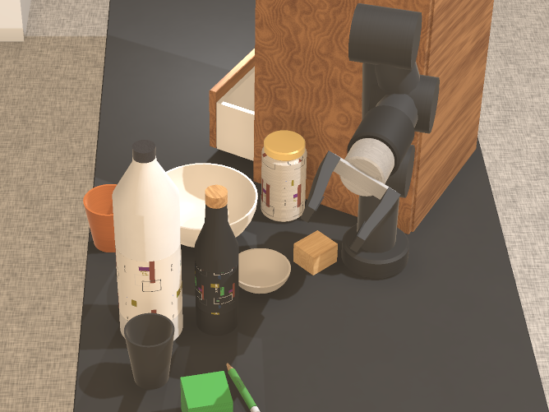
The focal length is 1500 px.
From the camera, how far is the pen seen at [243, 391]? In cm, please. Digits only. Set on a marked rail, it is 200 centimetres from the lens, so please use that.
200
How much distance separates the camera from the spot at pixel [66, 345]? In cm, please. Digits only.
305
